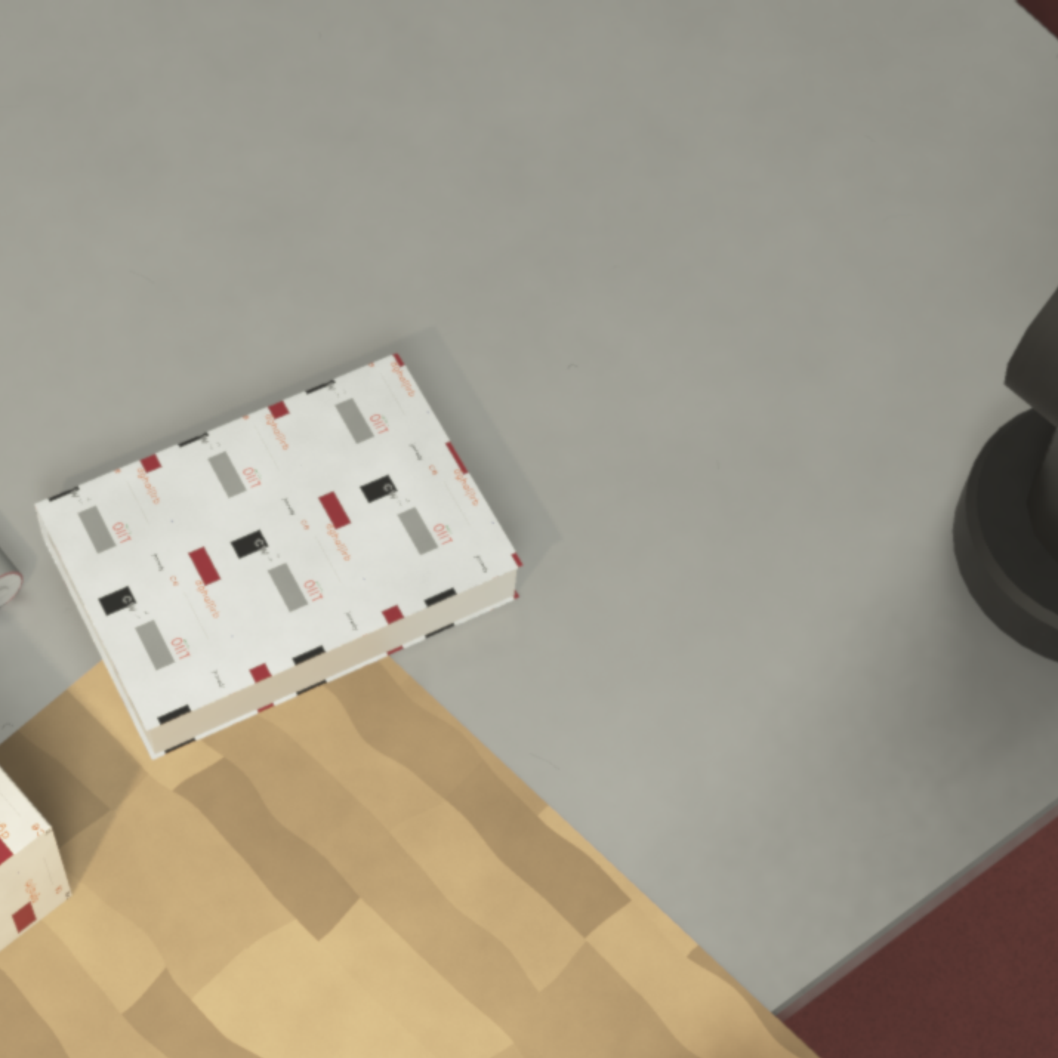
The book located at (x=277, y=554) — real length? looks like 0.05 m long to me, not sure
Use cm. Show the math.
Depth ≈ 108.3 cm
Opposite edges: (90, 633), (464, 467)
Apparent span = √((464 - 90)² + (633 - 467)²) = 409 px
Focal length ≈ 2470 px
Real span = depth × apparent span / focal length = 108.3 × 409 / 2470 = 17.9 cm
